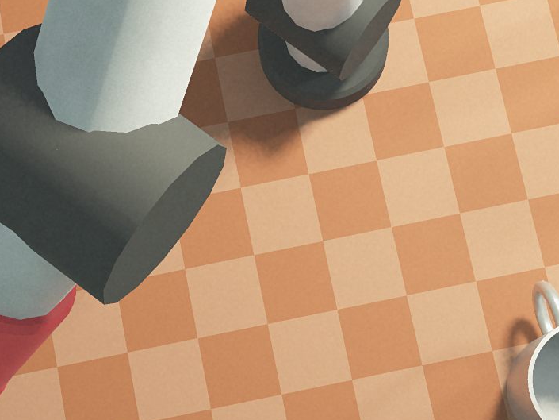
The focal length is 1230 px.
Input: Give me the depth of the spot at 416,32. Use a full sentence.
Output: The distance from the camera to the spot at 416,32 is 100.1 cm.
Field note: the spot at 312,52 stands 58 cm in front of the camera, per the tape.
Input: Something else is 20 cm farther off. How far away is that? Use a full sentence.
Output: That comes to 78 cm.
